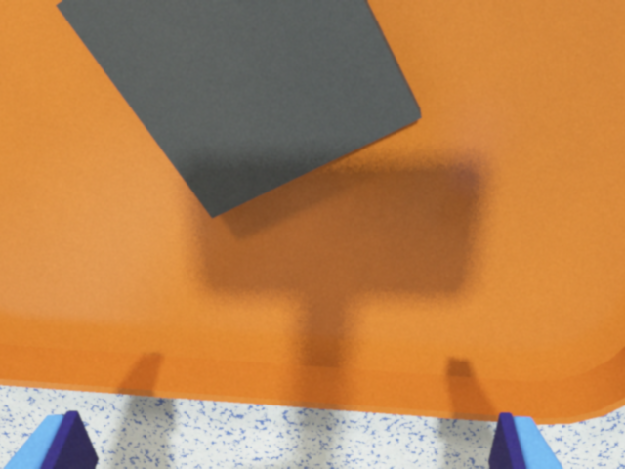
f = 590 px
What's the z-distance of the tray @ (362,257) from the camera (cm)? I'd estimate 14 centimetres.
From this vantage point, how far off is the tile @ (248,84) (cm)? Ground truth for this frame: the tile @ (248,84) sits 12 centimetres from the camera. 12 centimetres, as you mentioned.
